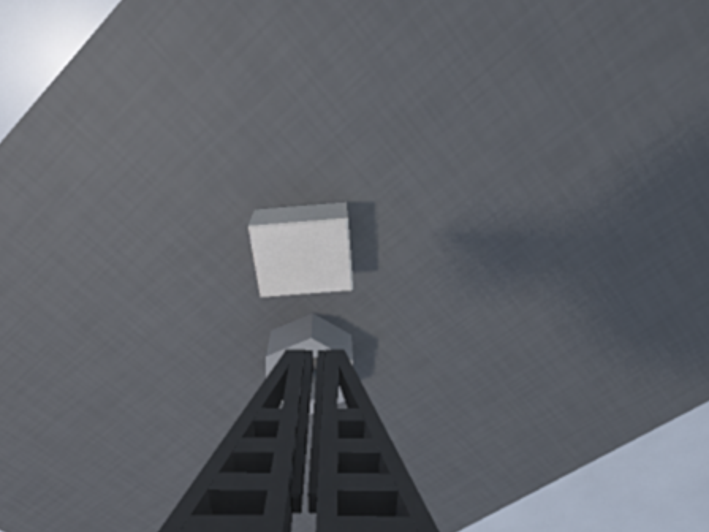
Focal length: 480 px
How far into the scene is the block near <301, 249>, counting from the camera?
15.6 cm.

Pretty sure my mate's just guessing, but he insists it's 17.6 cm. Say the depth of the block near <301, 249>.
15.6 cm.

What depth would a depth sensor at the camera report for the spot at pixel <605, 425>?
22.1 cm.

